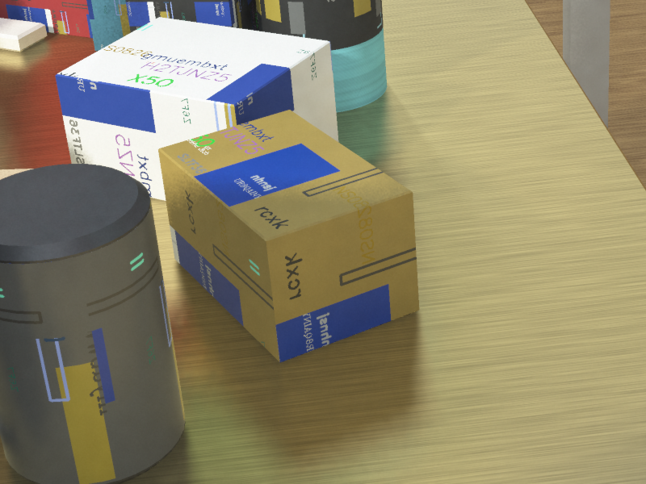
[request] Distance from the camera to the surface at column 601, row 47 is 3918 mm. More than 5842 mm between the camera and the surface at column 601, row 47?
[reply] No
